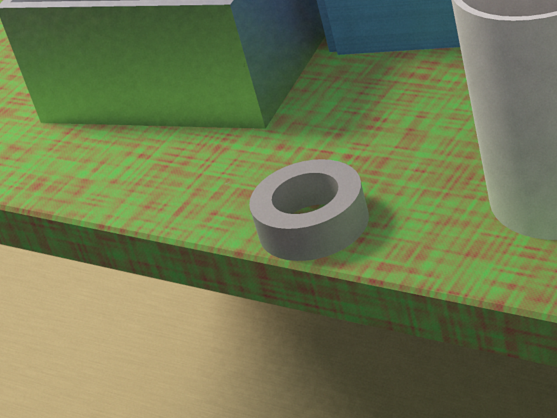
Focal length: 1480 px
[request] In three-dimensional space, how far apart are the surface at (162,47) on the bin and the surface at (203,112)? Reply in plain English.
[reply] In the real scene, the surface at (162,47) on the bin and the surface at (203,112) are separated by 4.3 centimetres, point to point.
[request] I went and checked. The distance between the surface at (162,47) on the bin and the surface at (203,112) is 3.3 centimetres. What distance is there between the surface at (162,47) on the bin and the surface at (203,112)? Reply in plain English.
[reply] The 3D distance between the surface at (162,47) on the bin and the surface at (203,112) comes to 3.3 centimetres.
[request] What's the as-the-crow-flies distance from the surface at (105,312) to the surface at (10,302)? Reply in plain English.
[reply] Taking depth into account, the surface at (105,312) and the surface at (10,302) are 11.2 centimetres apart.
